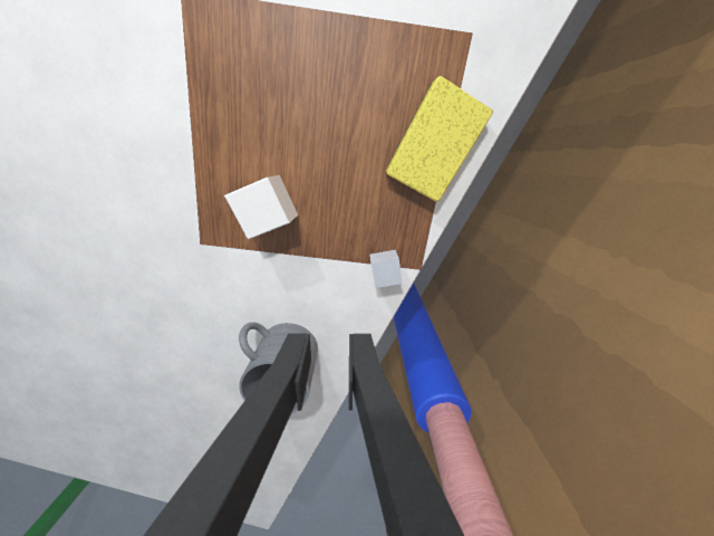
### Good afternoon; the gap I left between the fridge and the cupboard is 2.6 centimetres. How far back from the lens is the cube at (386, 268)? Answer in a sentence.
Seen from the camera, the cube at (386, 268) lies at a depth of 35.2 centimetres.

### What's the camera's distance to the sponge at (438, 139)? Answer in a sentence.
Seen from the camera, the sponge at (438, 139) lies at a depth of 30.6 centimetres.

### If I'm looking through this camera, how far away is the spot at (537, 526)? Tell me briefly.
The spot at (537, 526) sits 39.8 centimetres from the camera.

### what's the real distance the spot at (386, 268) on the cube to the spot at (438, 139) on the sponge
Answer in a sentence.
In the real scene, the spot at (386, 268) on the cube and the spot at (438, 139) on the sponge are separated by 15.6 centimetres, point to point.

